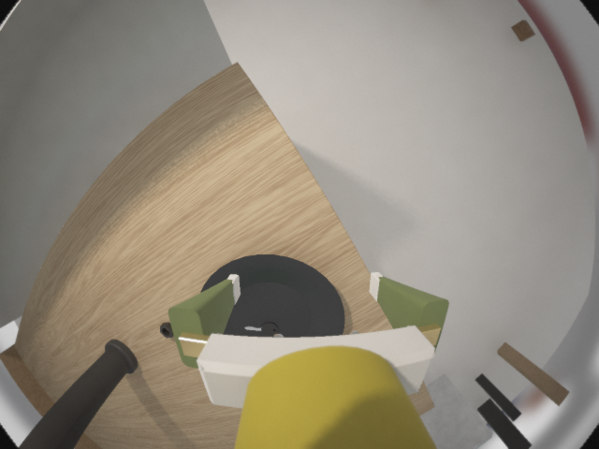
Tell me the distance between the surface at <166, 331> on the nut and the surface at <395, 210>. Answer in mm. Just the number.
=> 1099
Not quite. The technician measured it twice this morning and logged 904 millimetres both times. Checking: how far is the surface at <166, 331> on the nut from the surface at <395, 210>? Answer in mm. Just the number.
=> 904
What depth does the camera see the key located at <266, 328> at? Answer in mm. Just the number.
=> 268
